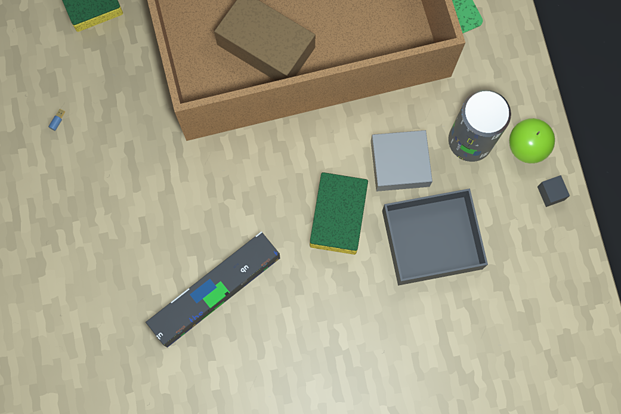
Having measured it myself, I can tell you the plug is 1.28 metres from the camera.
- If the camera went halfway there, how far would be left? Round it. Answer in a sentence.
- It works out to 0.64 metres.
